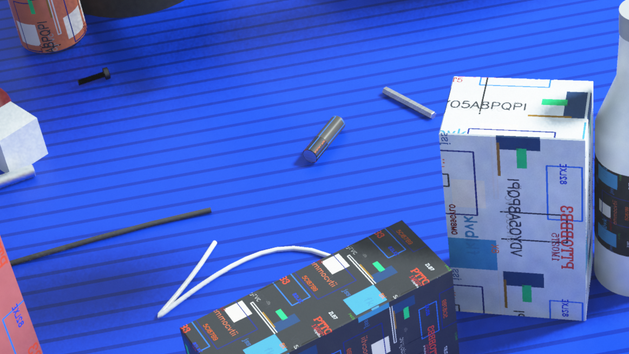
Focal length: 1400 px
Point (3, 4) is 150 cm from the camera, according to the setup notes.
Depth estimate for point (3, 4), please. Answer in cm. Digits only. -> 150
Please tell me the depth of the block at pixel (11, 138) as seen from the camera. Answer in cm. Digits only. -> 125
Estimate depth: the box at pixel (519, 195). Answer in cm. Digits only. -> 98
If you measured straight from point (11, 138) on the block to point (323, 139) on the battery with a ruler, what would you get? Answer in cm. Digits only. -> 27.9
